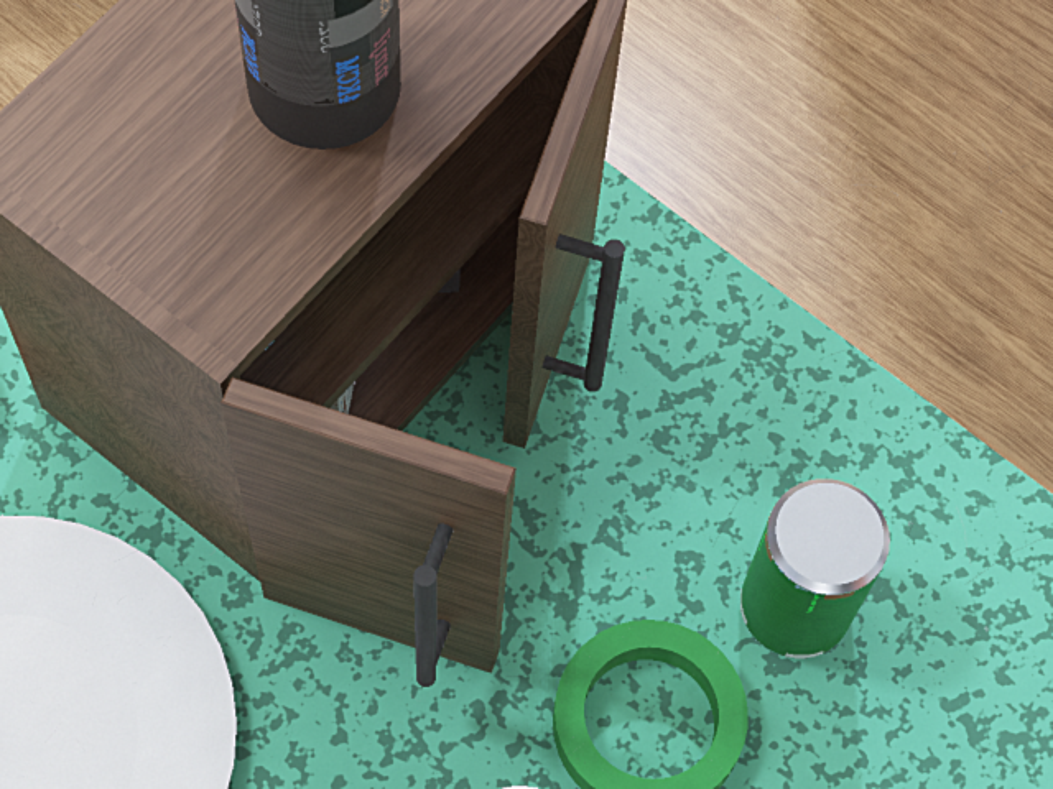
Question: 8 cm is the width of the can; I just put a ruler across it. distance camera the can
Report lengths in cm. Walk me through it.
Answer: Physical size ≈ 8.0 cm (from the question)
Edges: (761, 543), (866, 595)
Size in pixels = √((866 - 761)² + (595 - 543)²) = 117 px
Focal length ≈ 2170 px
Distance = focal length × physical size / size in pixels = 2170 × 8.0 / 117 = 148.4 cm
